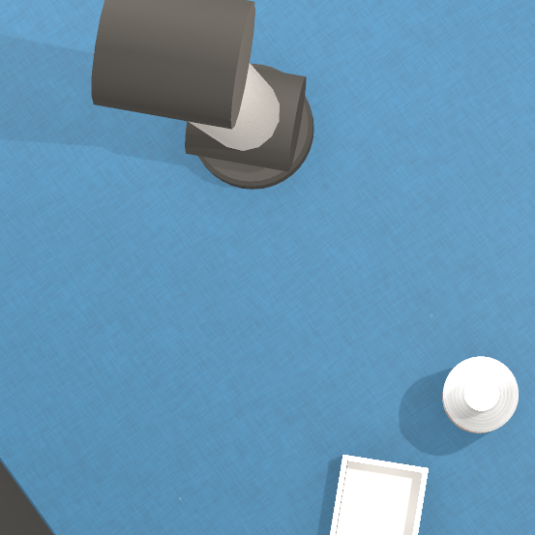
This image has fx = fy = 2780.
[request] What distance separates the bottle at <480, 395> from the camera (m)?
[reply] 2.35
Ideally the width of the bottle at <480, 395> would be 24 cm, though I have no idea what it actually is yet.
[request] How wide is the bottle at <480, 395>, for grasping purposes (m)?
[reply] 0.06
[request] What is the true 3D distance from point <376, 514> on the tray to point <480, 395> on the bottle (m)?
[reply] 0.19
